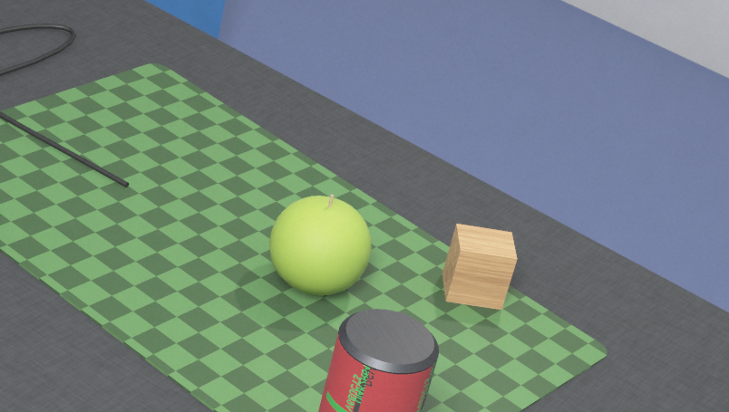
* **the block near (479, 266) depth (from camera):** 141.6 centimeters
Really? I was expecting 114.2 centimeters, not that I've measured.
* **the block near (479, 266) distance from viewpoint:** 141.6 centimeters
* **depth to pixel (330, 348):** 134.8 centimeters
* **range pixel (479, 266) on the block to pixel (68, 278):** 31.6 centimeters
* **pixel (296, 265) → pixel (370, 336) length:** 21.5 centimeters
